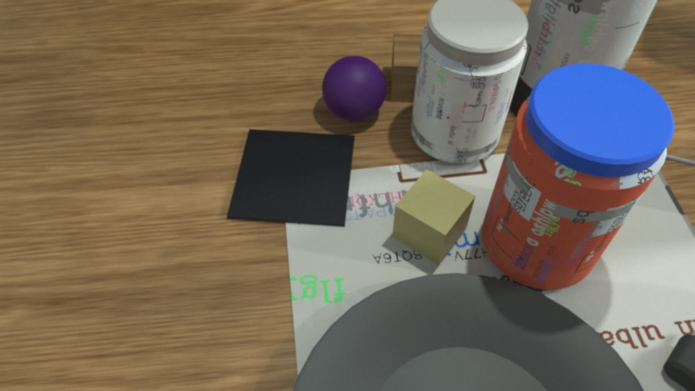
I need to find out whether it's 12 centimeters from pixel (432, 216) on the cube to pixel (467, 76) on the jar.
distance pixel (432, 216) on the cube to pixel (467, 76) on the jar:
10.2 centimeters
